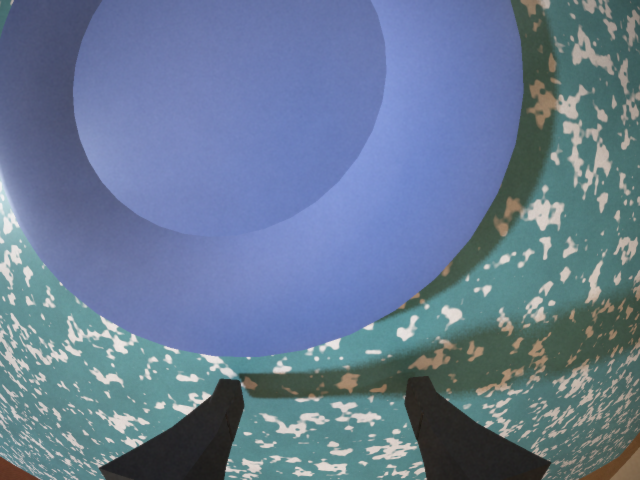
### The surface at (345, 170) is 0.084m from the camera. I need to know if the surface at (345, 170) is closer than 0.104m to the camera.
yes

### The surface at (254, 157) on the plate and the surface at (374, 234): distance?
0.038m

